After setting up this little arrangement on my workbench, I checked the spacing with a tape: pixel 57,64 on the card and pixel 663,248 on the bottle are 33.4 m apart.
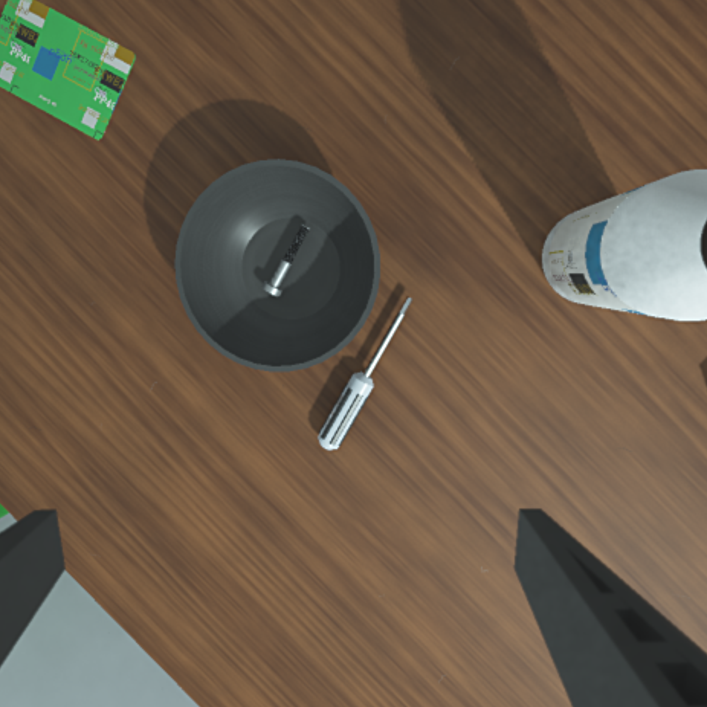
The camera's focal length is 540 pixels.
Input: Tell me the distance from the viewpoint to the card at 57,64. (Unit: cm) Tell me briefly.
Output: Around 30.9 centimeters.
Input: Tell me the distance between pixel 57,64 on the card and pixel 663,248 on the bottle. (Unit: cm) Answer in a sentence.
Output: That 33.4 m doesn't fit this picture. I'd estimate 33.4 centimeters.
